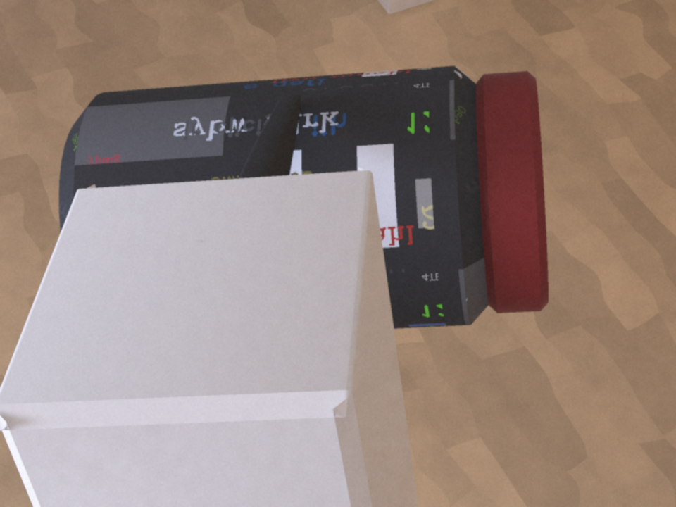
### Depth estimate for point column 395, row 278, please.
approx. 31.3 centimetres

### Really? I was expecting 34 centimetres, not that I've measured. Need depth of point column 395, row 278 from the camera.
approx. 31.3 centimetres

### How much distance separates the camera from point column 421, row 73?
approx. 32.6 centimetres

